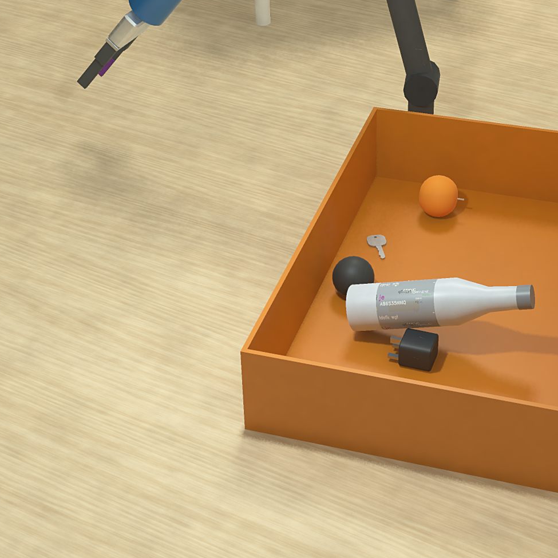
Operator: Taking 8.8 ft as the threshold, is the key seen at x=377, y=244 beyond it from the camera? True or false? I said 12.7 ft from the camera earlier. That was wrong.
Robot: false
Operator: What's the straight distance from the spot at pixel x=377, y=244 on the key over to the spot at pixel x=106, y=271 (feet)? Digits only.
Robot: 1.3
